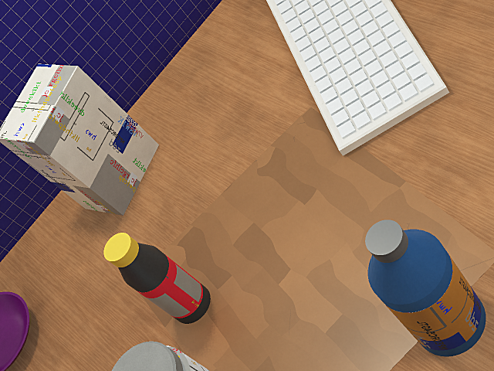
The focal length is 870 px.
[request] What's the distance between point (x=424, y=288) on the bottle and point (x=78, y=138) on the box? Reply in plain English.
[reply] Approximately 18.4 inches.
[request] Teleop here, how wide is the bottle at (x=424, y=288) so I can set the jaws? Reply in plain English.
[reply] Roughly 2.5 inches.
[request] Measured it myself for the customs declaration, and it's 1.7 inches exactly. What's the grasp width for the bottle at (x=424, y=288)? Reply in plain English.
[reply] Based on your figure, 1.7 inches.
